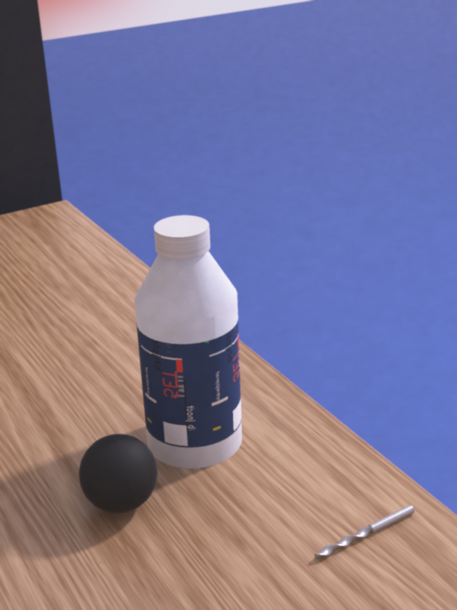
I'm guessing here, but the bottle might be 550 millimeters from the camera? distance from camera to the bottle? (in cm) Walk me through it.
True size ≈ 14.8 cm
Edge pixels: (182, 215), (192, 468)
Apparent size = √((192 − 182)² + (468 − 215)²) = 253 px
Focal length ≈ 940 px
Distance = focal length × true size ÷ apparent size = 940 × 14.8 ÷ 253 = 55.0 cm
